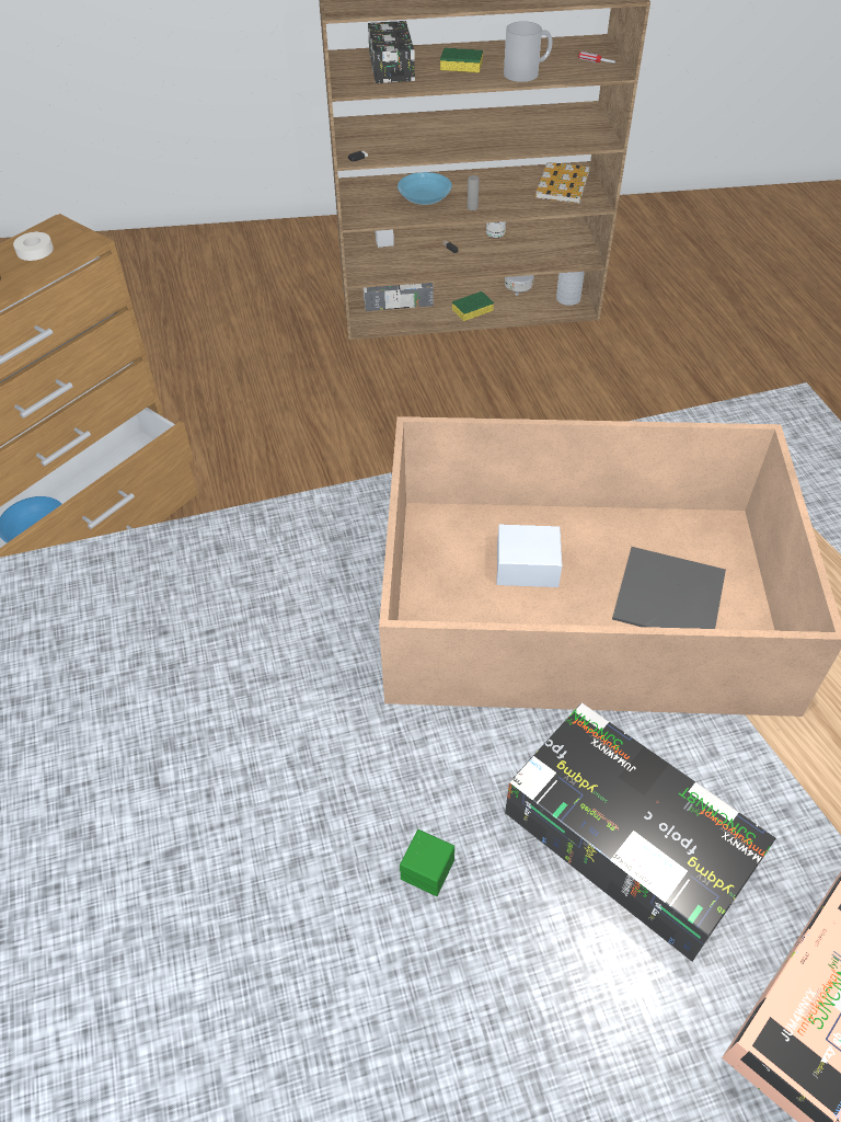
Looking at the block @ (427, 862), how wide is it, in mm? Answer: 36 mm
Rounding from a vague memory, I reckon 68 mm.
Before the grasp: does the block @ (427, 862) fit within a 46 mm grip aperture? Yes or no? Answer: yes
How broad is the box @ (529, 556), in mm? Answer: 63 mm
